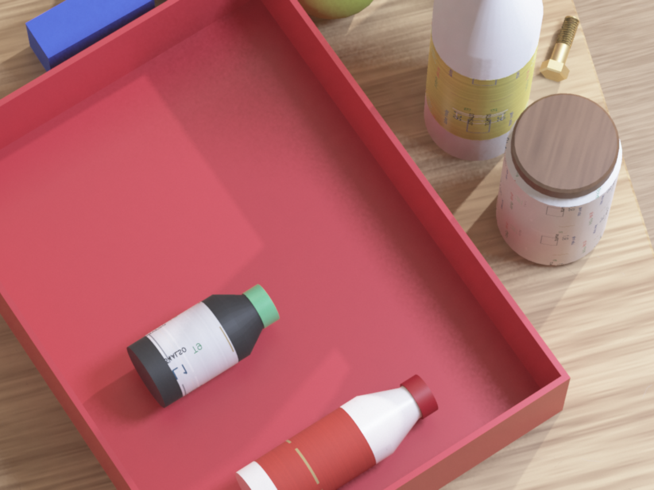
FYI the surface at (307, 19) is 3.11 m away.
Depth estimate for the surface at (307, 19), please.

3.11 m

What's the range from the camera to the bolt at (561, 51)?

3.19 m

